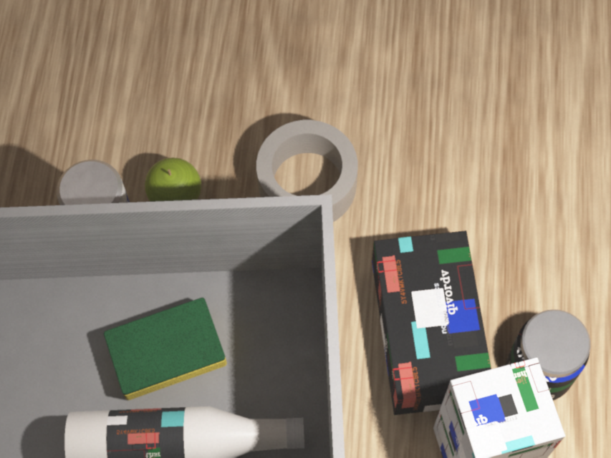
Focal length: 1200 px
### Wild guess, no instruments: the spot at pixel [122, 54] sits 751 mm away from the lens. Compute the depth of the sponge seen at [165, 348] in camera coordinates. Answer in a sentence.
In camera coordinates, the sponge seen at [165, 348] has a depth of 1233 mm.

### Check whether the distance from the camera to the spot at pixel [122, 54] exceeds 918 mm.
Yes.

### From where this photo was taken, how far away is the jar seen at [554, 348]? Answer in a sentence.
The distance between the lens and the jar seen at [554, 348] is 1155 mm.

